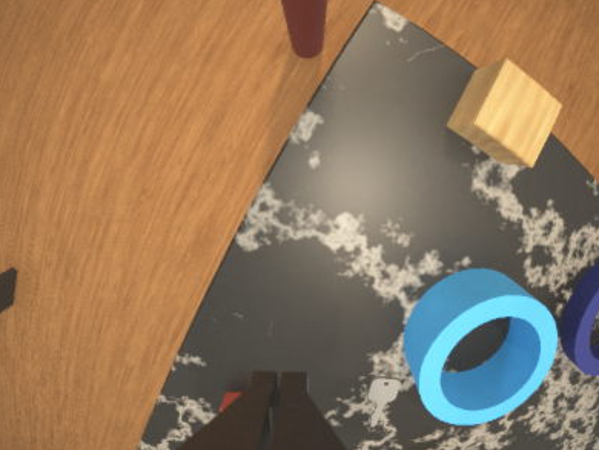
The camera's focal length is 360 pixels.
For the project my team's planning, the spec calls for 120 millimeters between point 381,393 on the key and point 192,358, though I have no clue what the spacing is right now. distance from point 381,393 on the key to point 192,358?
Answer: That's roughly 151 millimeters.
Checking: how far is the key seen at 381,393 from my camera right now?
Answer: 254 millimeters from the camera.
